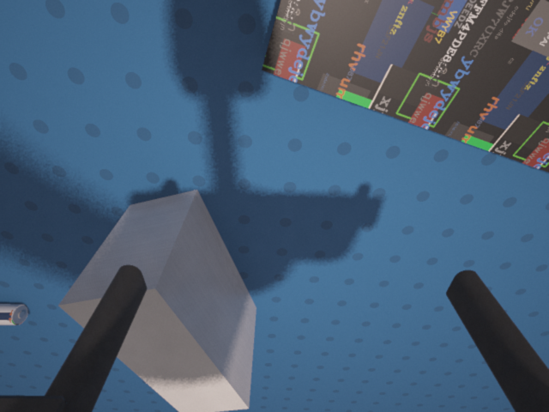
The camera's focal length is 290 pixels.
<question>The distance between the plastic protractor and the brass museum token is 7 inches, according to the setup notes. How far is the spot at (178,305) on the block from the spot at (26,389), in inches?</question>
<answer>Approximately 16.5 inches</answer>
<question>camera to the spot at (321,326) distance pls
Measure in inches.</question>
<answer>Approximately 11.6 inches</answer>
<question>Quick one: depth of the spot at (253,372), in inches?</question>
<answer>Approximately 13.9 inches</answer>
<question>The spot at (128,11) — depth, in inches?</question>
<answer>Approximately 5.5 inches</answer>
